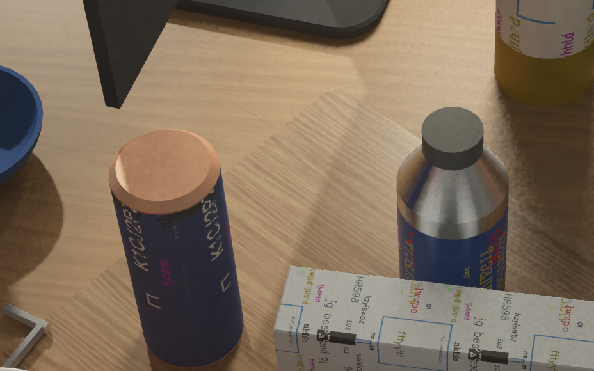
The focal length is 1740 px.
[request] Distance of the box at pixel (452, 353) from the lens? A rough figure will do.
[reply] 0.79 meters
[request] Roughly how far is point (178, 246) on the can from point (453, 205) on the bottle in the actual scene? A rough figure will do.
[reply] 0.14 meters
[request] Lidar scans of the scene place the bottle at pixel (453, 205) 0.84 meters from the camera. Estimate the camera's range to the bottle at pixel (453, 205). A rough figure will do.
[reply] 0.84 meters
